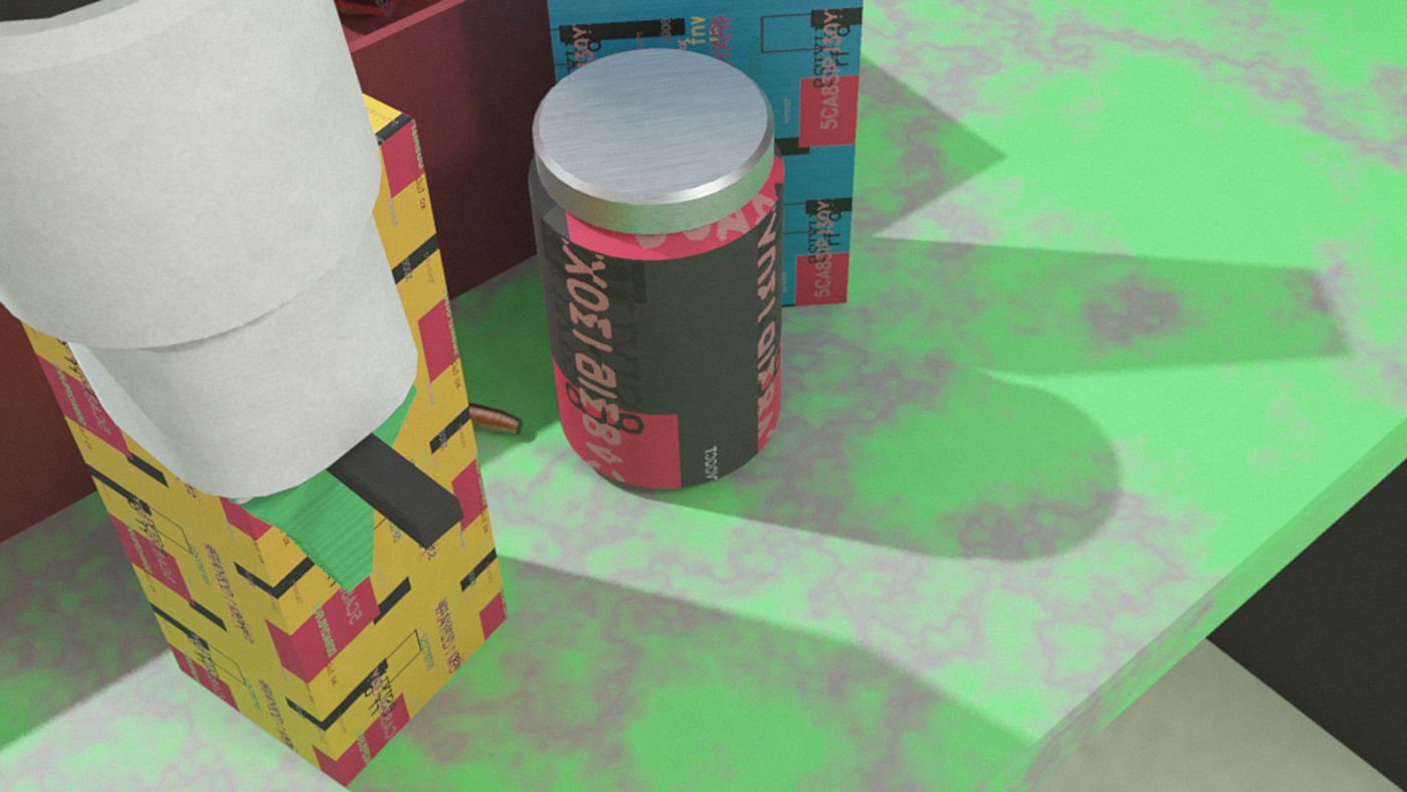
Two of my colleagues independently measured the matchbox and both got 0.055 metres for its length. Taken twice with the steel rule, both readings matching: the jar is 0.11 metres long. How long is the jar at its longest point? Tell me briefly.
0.11 metres.
